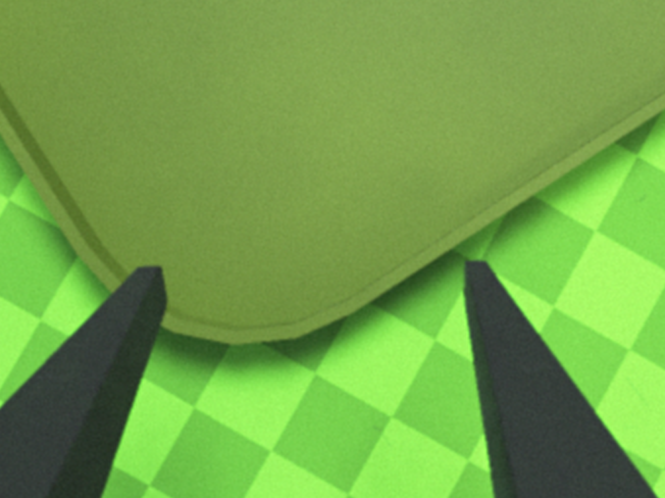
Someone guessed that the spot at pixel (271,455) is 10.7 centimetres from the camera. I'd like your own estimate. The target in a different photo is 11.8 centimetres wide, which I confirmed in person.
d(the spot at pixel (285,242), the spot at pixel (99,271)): 3.6 centimetres
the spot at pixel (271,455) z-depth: 16.3 centimetres
